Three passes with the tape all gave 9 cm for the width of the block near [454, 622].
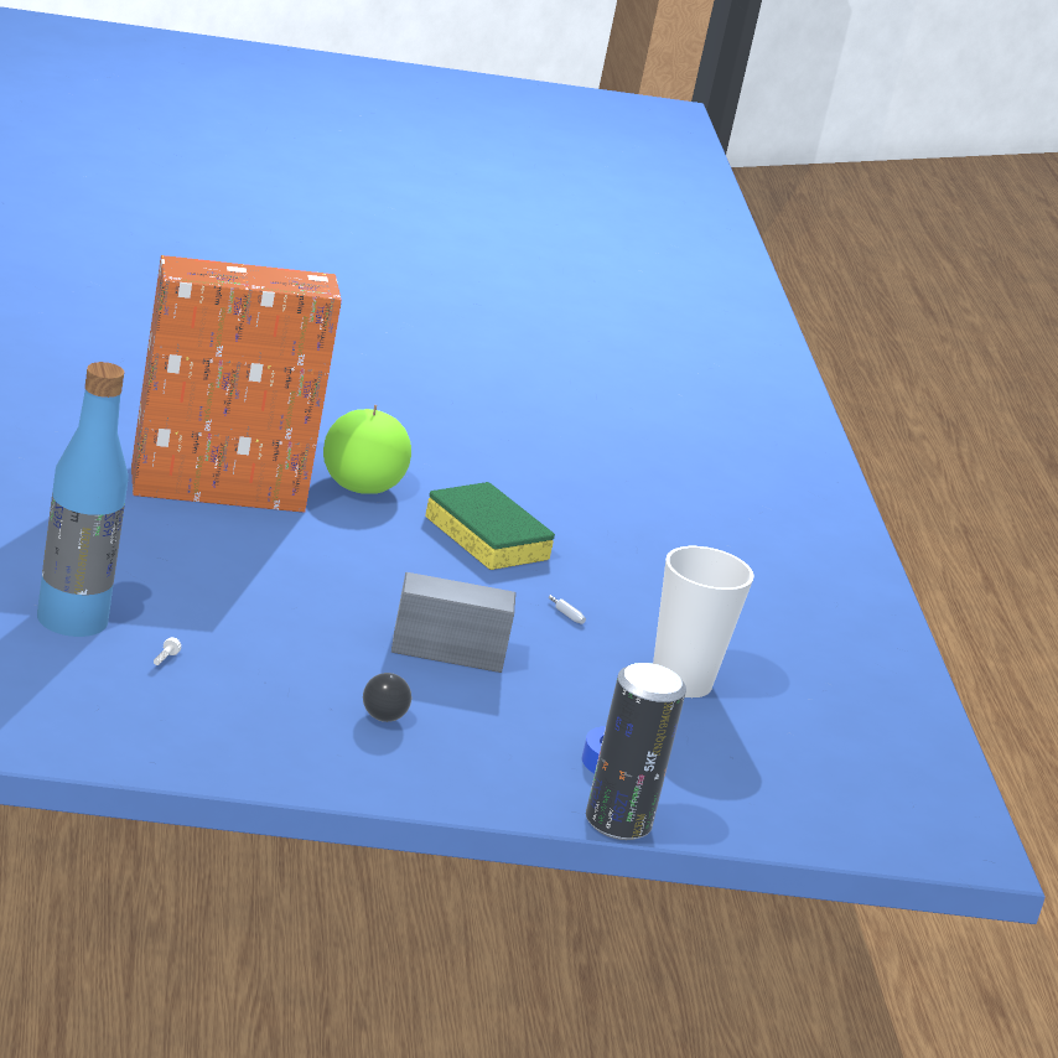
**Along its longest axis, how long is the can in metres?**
0.13m.

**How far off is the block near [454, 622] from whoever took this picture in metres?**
It's 2.35m away.

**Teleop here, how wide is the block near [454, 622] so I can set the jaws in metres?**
0.09m wide.

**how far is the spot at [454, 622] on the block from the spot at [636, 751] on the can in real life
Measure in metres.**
0.26m

